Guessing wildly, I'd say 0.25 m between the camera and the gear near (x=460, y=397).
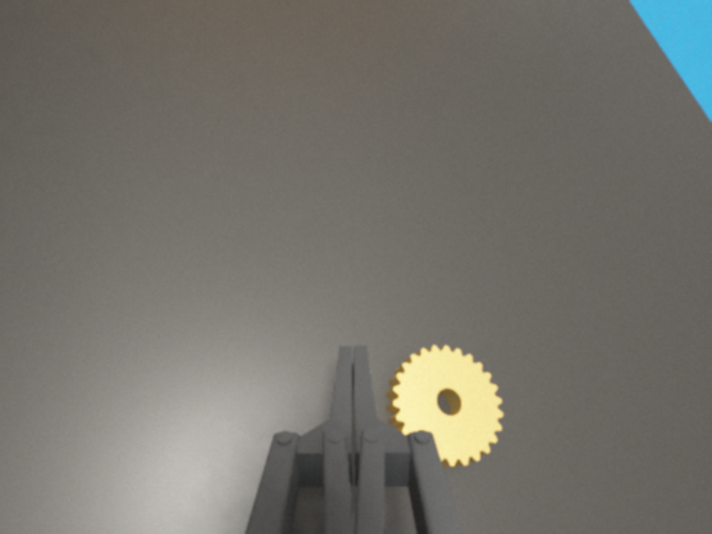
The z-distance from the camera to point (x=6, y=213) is 0.2 m.
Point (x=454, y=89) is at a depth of 0.33 m.
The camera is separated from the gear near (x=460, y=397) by 0.2 m.
